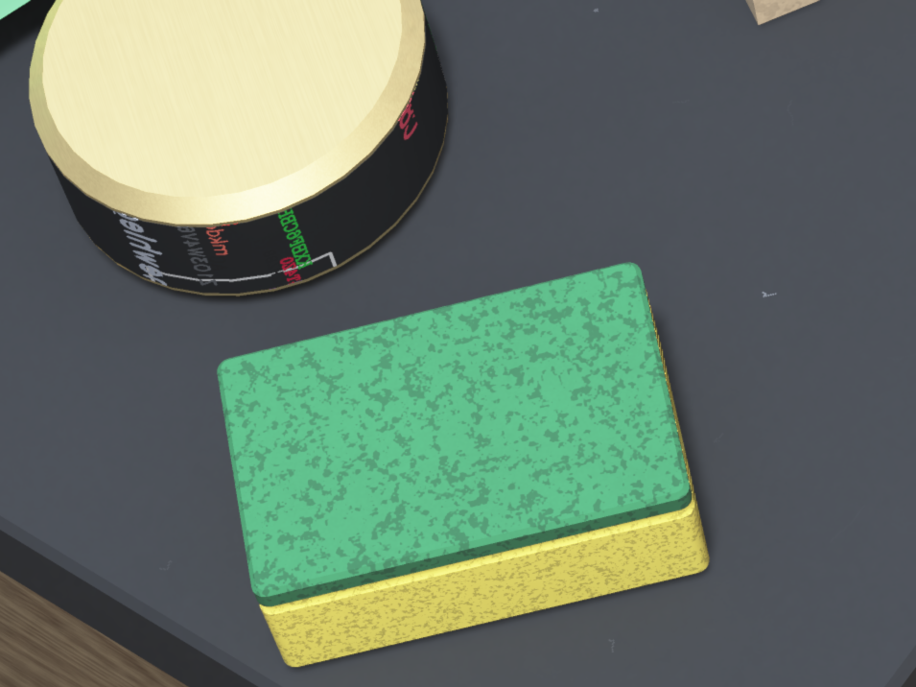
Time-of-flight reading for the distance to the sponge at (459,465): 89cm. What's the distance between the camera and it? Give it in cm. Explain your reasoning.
Distance = 89.0 cm (your figure)
So the depth is 89.0 cm.
